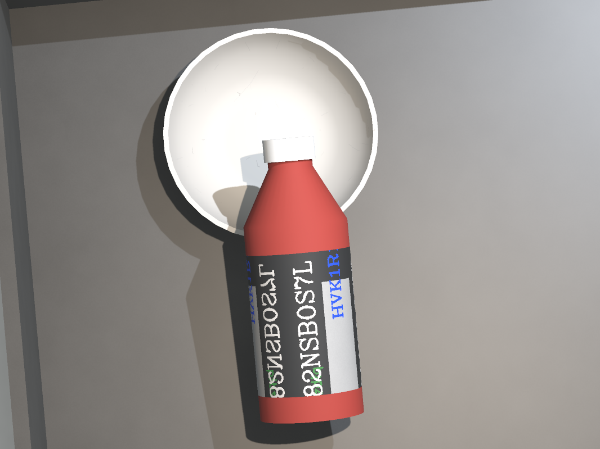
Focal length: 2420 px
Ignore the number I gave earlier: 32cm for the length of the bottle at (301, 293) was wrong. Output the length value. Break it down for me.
Distance ≈ 138.4 cm
Opposite edges: (287, 138), (312, 422)
Size in the image = √((312 - 287)² + (422 - 138)²) = 285 px
True size = distance × size in the image / focal length = 138.4 × 285 / 2420 = 16.3 cm
